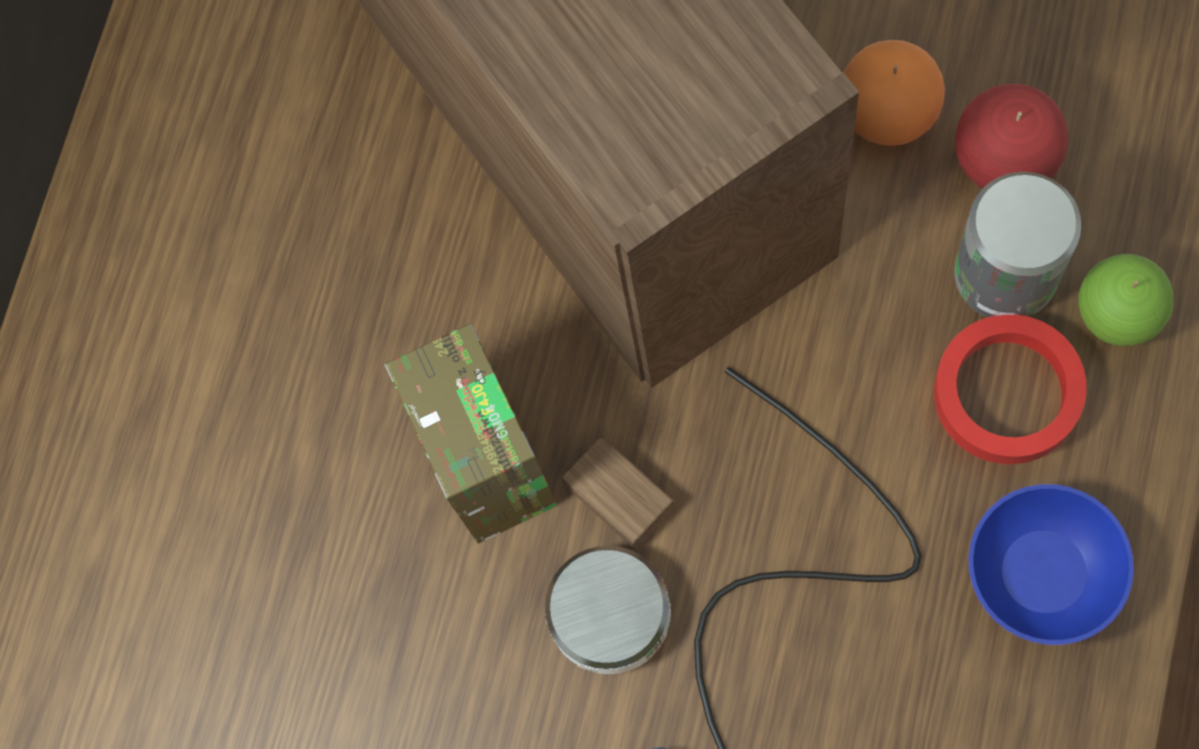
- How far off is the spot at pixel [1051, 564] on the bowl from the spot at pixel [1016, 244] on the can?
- 0.22 m
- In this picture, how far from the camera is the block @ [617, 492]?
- 1.38 m
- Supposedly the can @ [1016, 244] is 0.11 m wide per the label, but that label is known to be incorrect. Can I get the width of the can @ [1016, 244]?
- 0.07 m
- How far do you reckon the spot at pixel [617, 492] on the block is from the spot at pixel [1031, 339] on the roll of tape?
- 0.31 m
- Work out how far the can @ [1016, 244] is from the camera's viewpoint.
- 1.32 m
